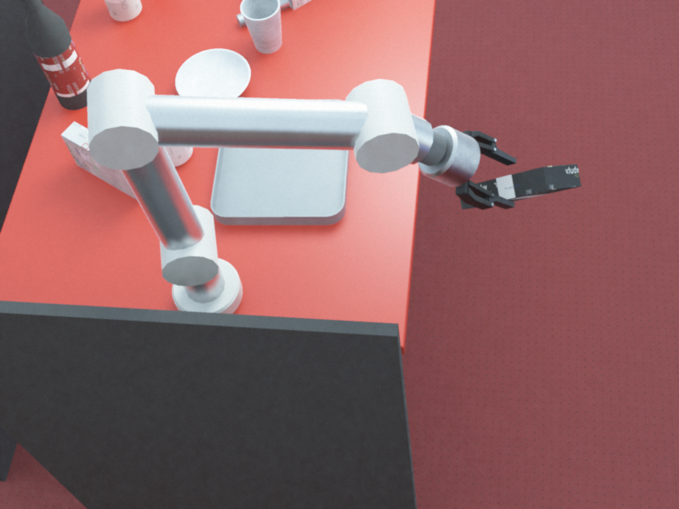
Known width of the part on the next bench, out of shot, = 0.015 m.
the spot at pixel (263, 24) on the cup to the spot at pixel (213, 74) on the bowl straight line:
0.15 m
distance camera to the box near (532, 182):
1.5 m
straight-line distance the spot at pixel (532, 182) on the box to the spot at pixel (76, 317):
0.71 m
